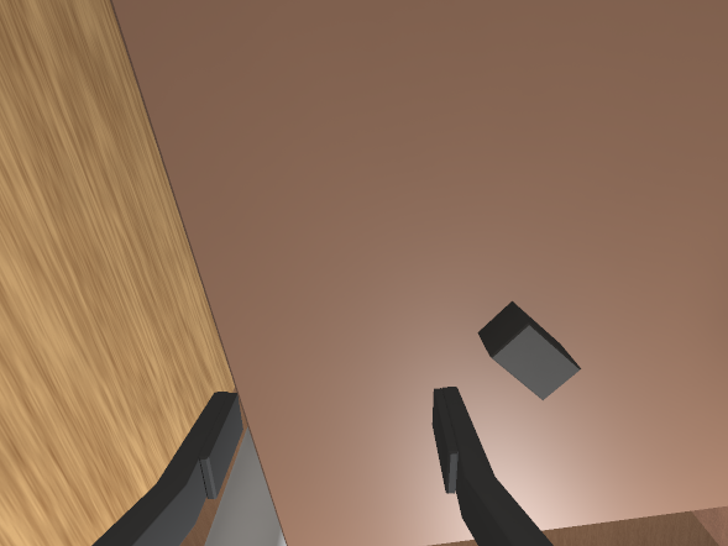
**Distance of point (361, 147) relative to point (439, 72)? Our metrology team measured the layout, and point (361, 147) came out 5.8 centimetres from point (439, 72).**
5.8 centimetres

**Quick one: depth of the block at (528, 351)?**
~25.3 centimetres

